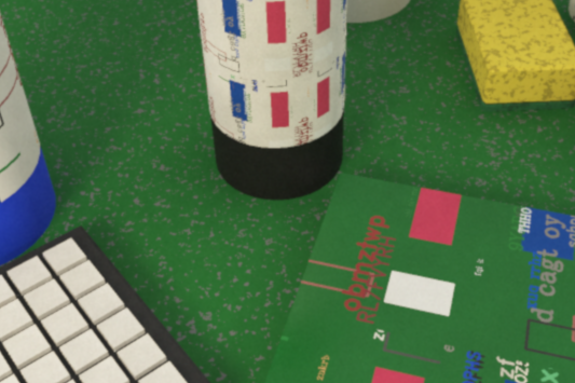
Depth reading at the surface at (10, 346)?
38.7 centimetres

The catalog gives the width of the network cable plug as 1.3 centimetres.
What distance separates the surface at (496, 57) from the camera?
50.5 centimetres

